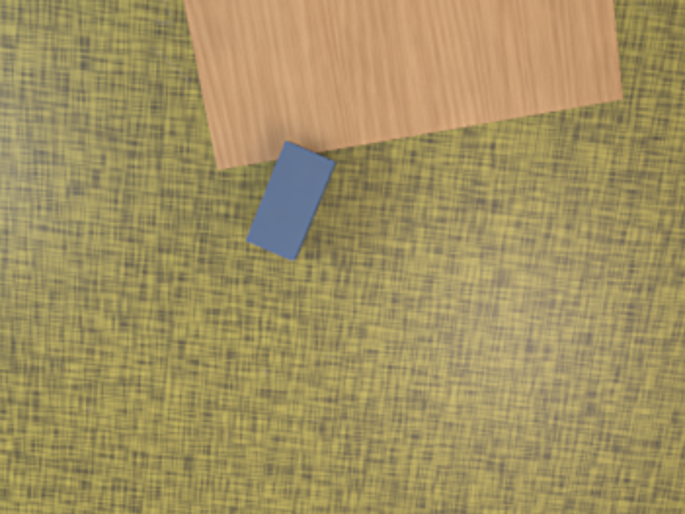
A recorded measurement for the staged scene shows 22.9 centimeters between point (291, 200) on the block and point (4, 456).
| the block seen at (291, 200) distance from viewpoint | 39.3 centimeters |
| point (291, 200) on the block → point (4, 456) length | 22.9 centimeters |
